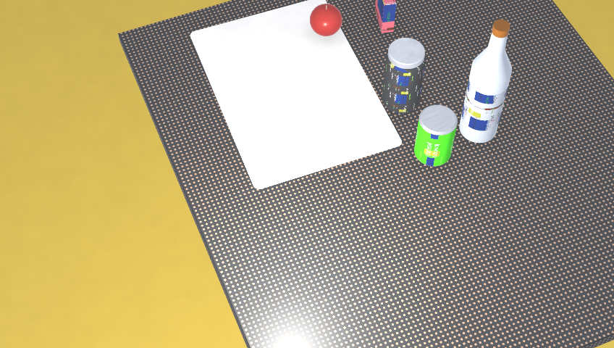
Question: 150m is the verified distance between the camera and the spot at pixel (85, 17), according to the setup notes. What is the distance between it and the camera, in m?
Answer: About 3.09m, going by the photo. Is 150m a typo?

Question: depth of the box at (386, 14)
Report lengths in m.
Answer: Estimated at 2.15m.

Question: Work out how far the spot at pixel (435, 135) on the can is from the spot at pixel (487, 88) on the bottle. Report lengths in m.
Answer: ~0.13m

